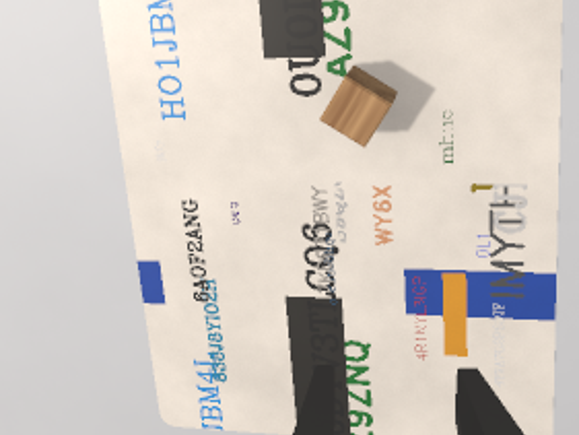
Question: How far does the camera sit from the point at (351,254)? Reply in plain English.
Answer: That's 0.437 meters.

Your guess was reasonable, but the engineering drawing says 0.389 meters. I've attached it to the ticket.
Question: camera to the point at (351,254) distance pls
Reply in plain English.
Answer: It's 0.389 meters away.

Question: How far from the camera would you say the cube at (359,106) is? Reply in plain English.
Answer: The depth is 0.333 meters.

